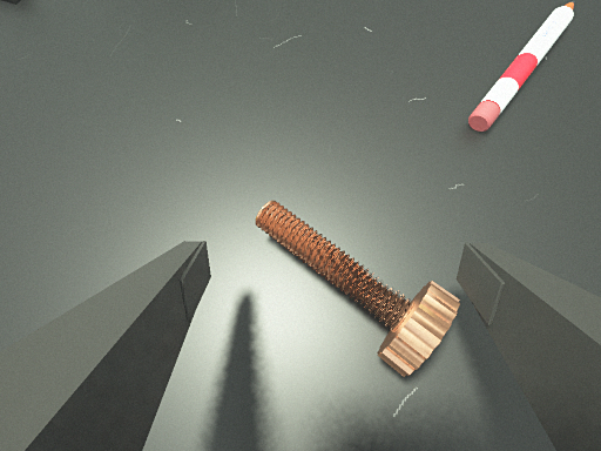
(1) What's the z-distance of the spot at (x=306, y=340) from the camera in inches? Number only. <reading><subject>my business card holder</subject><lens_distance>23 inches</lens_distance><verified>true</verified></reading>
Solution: 6.1
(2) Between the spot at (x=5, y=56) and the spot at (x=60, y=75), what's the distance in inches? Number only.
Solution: 2.2
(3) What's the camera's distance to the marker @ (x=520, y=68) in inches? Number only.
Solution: 7.6
